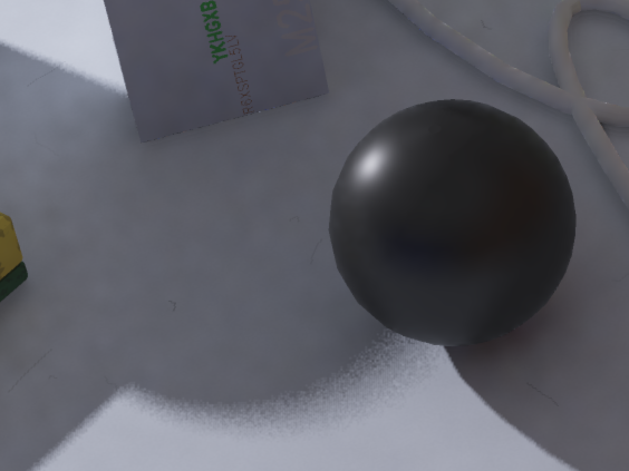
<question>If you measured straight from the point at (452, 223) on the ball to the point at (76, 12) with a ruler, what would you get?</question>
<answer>0.229 m</answer>
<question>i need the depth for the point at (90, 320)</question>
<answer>0.937 m</answer>
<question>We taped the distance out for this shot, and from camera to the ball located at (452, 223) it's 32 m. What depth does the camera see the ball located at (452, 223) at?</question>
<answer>That 32 m doesn't fit this picture. I'd estimate 0.859 m.</answer>
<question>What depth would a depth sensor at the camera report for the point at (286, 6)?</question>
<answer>0.971 m</answer>
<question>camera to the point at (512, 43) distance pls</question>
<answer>0.999 m</answer>
